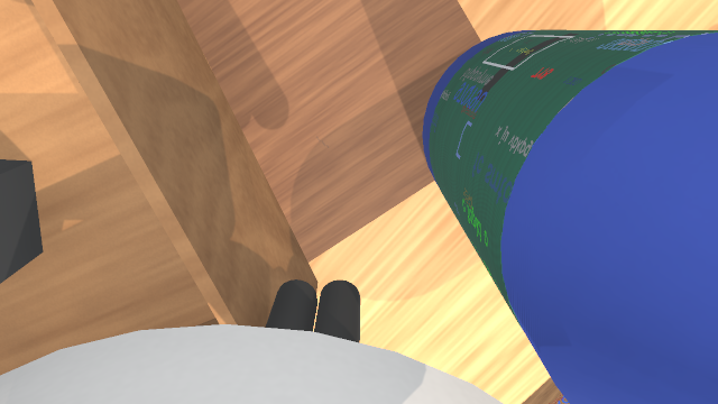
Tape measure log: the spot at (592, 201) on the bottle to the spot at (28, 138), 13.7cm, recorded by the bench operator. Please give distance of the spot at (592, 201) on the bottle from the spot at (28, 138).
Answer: 13.7cm
